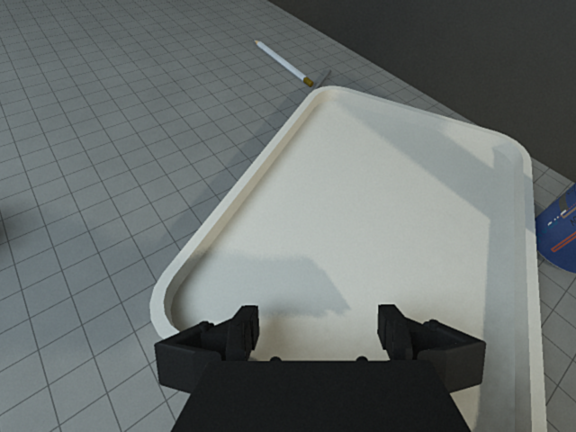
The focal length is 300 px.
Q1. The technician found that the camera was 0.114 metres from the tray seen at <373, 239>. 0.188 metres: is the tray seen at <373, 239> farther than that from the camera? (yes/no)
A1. no

